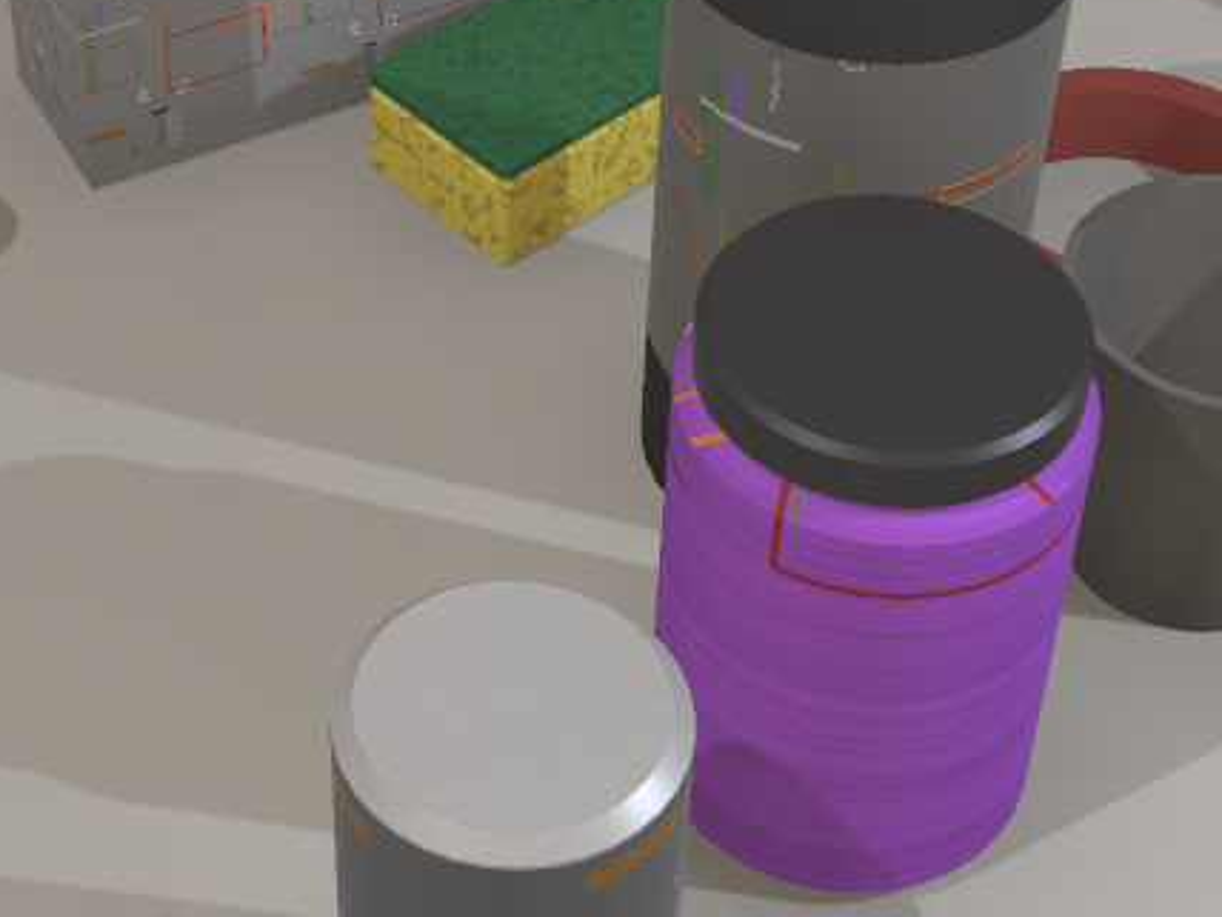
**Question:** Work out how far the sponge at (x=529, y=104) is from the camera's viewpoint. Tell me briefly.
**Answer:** Maybe 78.5 cm.

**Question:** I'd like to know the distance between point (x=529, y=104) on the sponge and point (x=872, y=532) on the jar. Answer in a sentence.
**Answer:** They're about 25.1 cm apart.

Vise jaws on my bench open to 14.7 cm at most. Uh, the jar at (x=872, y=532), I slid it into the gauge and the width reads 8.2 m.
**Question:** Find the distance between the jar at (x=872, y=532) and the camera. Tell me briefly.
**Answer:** Close to 55.6 cm.

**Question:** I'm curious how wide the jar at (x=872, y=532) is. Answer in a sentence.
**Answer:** About 8.2 cm, going by the photo. Is 8.2 m a typo?

